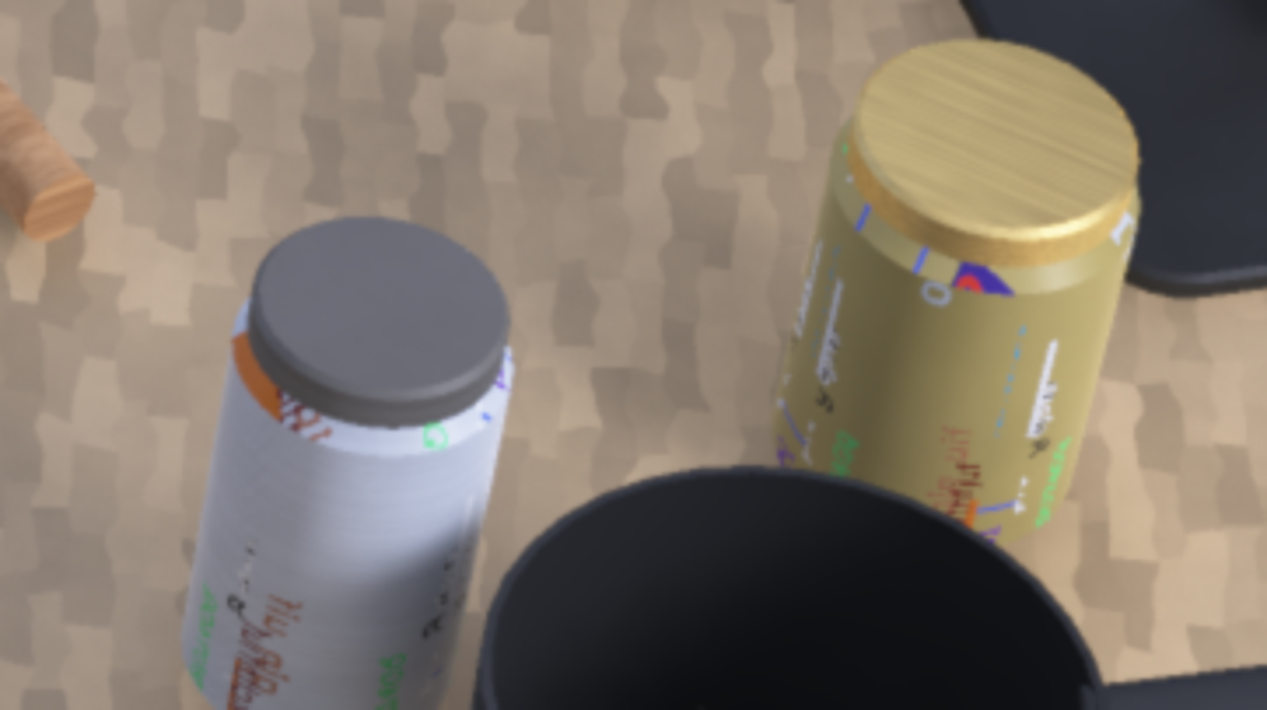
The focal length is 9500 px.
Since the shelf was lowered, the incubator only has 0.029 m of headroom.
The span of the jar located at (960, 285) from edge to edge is 0.08 m.
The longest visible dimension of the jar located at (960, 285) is 0.13 m.
